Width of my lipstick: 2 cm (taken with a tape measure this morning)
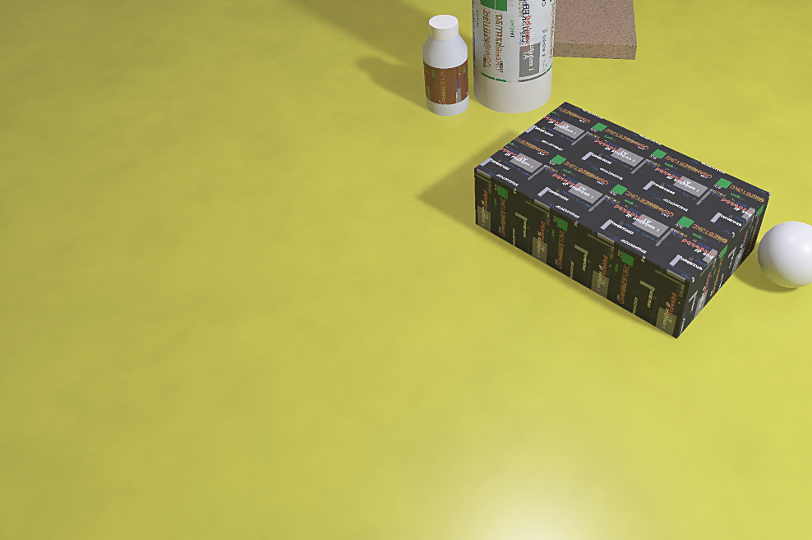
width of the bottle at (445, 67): 5 cm
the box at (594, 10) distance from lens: 102 cm
